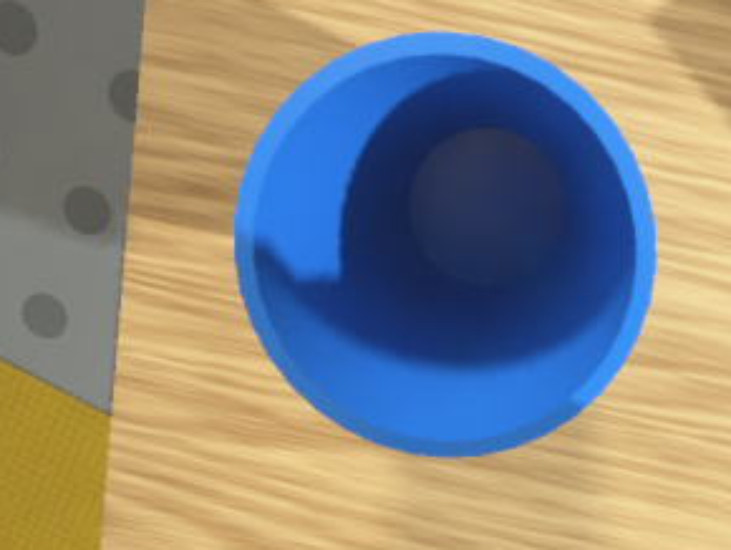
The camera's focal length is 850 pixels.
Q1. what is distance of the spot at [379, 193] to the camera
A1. 19.7 cm

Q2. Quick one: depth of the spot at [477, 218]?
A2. 22.1 cm

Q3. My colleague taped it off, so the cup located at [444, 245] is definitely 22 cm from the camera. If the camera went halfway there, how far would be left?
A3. 11 cm

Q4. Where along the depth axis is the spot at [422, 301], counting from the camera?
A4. 19.5 cm

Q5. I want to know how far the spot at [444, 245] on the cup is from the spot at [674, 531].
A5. 10.3 cm

